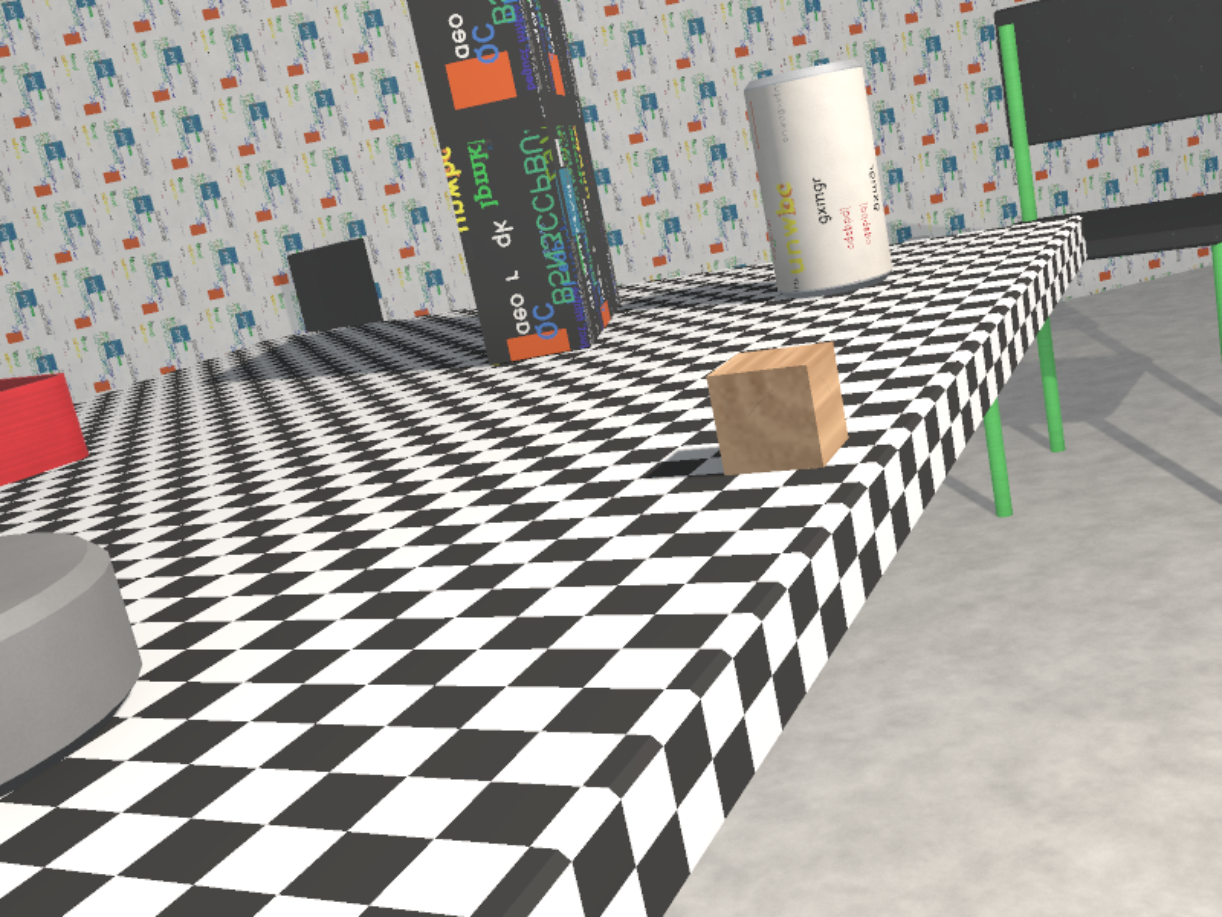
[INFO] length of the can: 12.1 centimeters
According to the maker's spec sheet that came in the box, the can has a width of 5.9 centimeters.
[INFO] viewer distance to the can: 63.2 centimeters
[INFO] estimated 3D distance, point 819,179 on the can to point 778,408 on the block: 32.2 centimeters
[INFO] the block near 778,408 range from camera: 34.2 centimeters
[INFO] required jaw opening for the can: 5.9 centimeters
